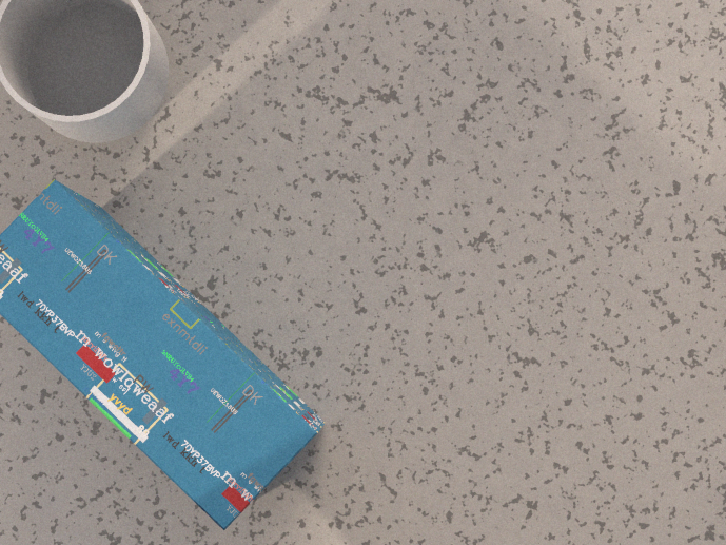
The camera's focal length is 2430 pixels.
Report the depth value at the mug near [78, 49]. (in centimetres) 128.7
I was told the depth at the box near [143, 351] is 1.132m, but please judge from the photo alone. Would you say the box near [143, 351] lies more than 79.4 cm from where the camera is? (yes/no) yes
